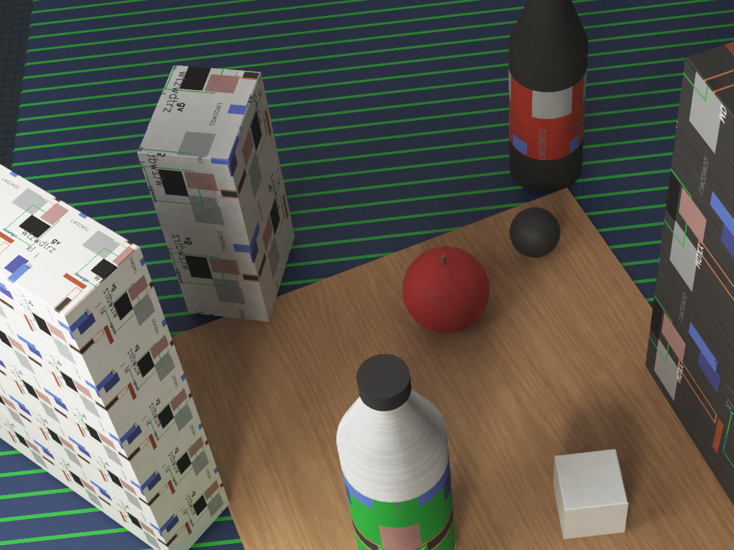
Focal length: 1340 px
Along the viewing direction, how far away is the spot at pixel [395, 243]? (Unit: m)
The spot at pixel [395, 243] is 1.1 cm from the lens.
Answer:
I think there's been a mix-up: it looks like 1.082 m, not 1.1 cm.
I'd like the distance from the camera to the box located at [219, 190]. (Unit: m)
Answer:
approx. 0.925 m
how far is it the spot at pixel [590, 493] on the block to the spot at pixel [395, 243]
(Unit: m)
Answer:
approx. 0.293 m
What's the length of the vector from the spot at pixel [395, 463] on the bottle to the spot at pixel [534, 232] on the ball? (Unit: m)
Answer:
approx. 0.315 m
